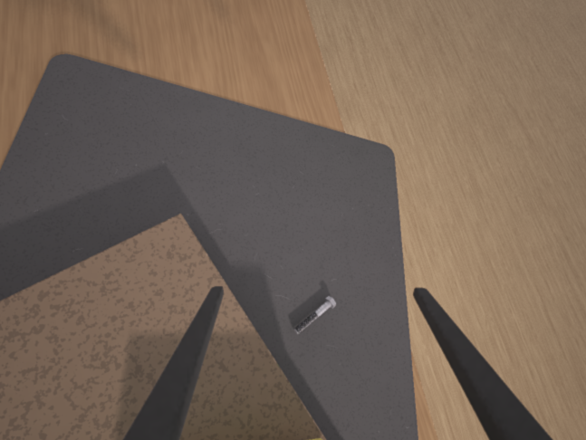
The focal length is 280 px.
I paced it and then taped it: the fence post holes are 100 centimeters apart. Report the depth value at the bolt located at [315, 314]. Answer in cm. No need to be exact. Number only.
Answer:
20
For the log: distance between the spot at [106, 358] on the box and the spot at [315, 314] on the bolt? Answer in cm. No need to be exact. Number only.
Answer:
13
